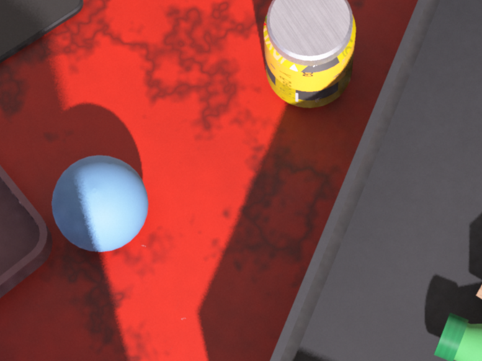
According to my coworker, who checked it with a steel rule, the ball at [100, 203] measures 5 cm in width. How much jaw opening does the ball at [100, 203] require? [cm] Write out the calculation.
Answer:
Physical size = 5.0 cm, as given
There's nothing to calculate: the width is 5.0 cm.
